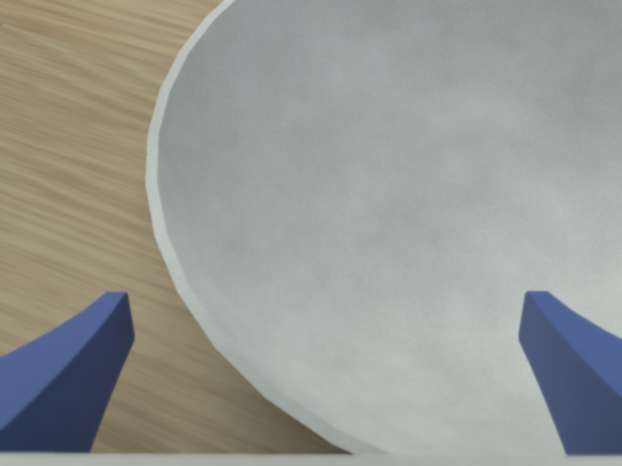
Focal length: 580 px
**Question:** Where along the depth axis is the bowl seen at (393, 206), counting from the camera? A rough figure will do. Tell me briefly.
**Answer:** 21 centimetres from the camera.

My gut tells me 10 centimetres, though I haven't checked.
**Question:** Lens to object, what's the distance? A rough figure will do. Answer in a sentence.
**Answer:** That's 21 centimetres.

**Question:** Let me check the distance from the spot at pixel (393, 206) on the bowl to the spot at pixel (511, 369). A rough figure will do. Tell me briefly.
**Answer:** 7 centimetres

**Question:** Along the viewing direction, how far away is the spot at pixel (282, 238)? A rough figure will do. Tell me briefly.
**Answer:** Somewhere near 19 centimetres.

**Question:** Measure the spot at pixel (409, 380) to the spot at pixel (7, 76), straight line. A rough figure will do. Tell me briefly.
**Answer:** 22 centimetres or so.

